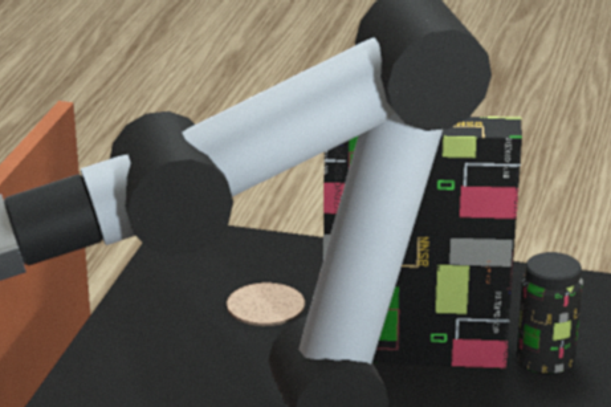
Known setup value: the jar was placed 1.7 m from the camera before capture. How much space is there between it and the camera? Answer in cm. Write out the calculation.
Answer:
Depth = 170.0 cm (as stated)
Answer: 170.0 cm
